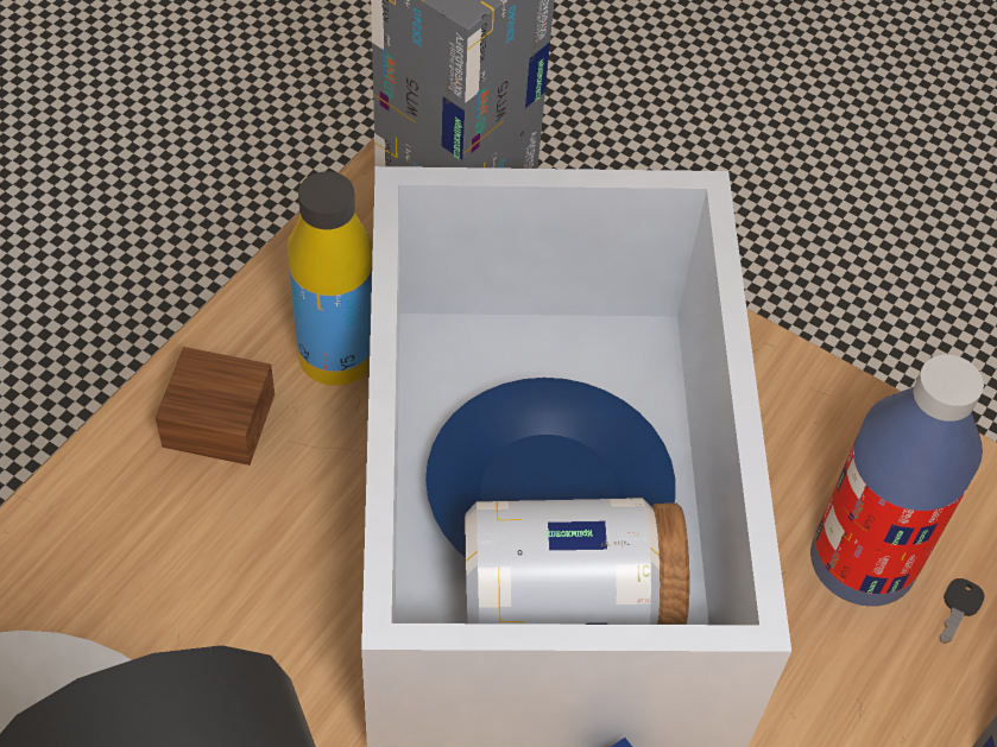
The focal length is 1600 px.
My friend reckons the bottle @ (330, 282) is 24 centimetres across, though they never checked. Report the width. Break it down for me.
Depth: about 89.6 cm
Opposite edges: (290, 278), (371, 278)
Apparent size = 371 - 290 = 81 px
Real size = depth * apparent size / focal length = 89.6 * 81 / 1600 = 4.5 cm
